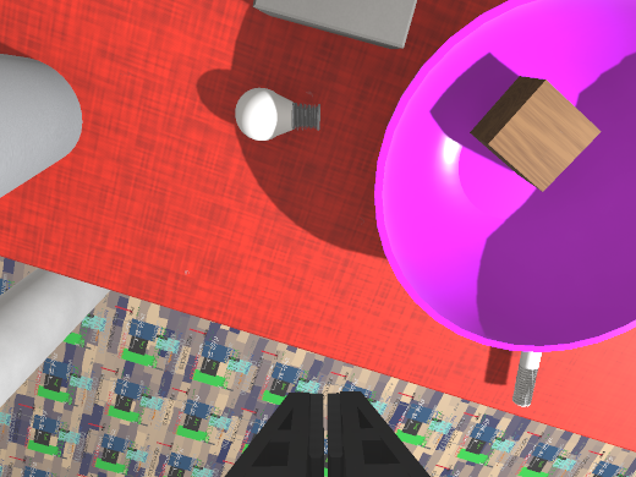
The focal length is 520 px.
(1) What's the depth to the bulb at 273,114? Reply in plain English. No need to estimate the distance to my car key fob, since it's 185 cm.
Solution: Its depth is about 22 cm.
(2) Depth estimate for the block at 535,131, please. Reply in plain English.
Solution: Approximately 21 cm.
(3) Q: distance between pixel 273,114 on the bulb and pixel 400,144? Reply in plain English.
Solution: Close to 6 cm.
